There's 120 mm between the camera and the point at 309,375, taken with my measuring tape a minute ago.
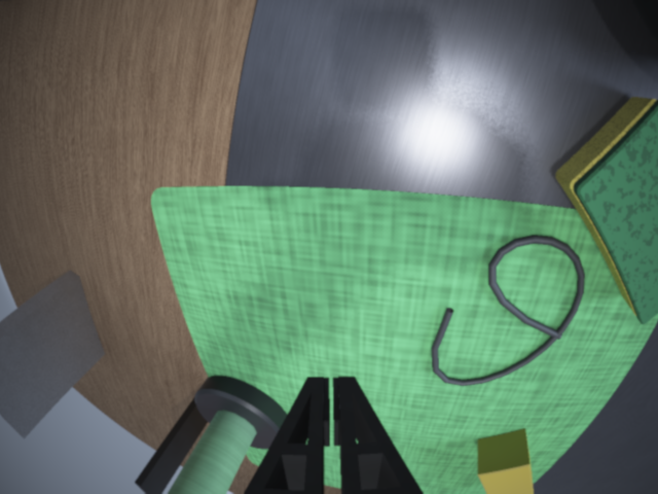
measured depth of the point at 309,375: 120 mm
